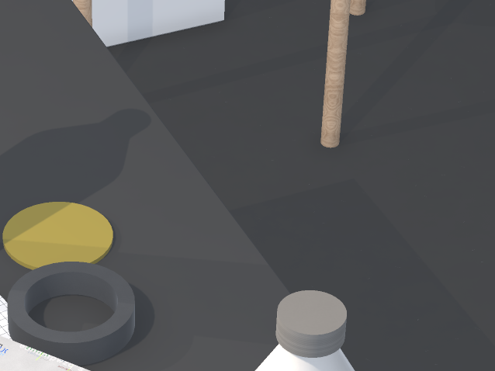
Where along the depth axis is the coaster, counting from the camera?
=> 1.8 metres
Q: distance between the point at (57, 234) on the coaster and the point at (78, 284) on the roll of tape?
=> 0.08 metres
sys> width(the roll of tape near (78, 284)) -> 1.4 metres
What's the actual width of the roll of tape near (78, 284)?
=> 1.4 metres can't be right. It looks like about 0.1 metres.
